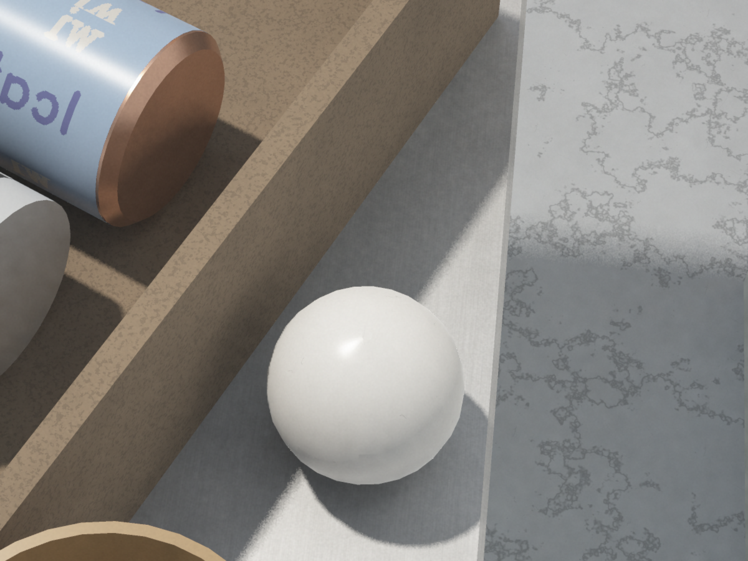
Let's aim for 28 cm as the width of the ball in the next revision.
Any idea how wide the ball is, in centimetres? Approx. 6 cm.
